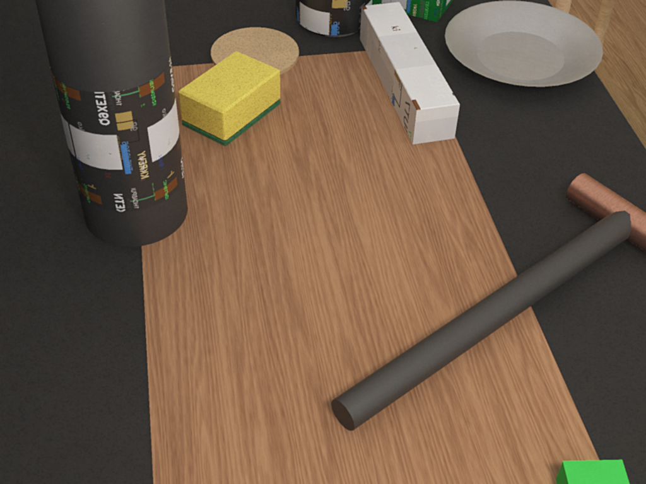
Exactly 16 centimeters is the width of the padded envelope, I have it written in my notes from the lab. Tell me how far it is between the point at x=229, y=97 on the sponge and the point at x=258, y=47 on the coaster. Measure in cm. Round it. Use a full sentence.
In the real scene, the point at x=229, y=97 on the sponge and the point at x=258, y=47 on the coaster are separated by 15 centimeters, point to point.

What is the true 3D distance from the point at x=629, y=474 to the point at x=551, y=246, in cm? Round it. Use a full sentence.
Measured in 3D, the distance from the point at x=629, y=474 to the point at x=551, y=246 is 22 centimeters.

